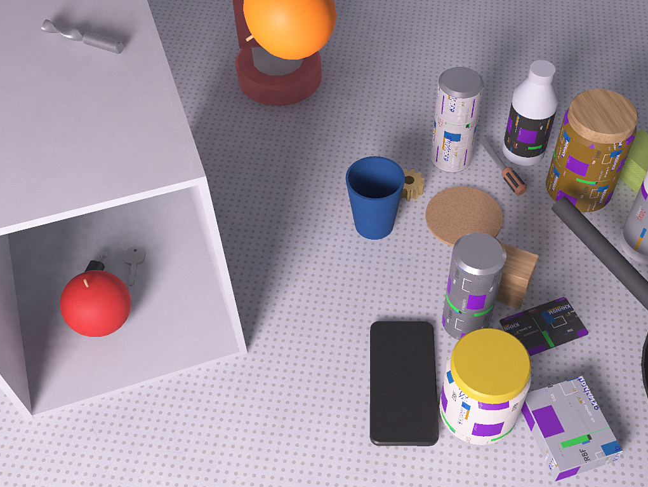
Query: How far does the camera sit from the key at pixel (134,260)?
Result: The depth of the key at pixel (134,260) is 911mm.
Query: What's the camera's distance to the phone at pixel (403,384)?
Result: The distance from the camera to the phone at pixel (403,384) is 831mm.
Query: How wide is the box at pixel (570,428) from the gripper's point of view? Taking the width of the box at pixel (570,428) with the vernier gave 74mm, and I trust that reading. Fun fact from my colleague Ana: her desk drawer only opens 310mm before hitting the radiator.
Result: For the box at pixel (570,428), the width is 74mm.
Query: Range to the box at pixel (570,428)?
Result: The box at pixel (570,428) has a depth from the camera of 792mm.
